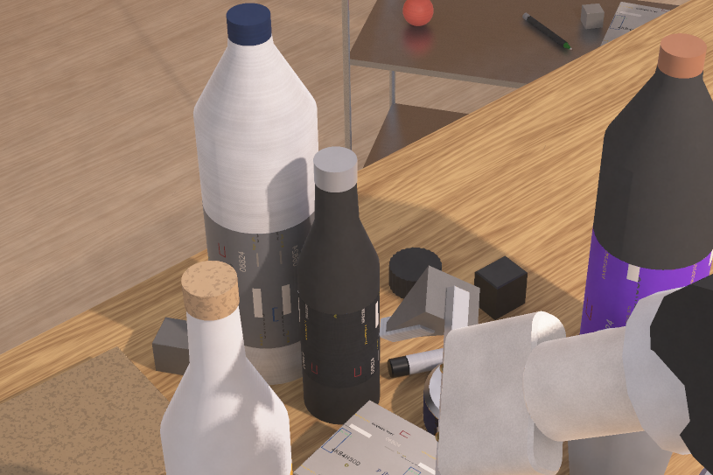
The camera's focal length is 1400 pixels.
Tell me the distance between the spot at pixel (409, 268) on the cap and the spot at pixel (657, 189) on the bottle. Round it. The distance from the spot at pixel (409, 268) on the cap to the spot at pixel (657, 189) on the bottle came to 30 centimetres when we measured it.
30 centimetres.

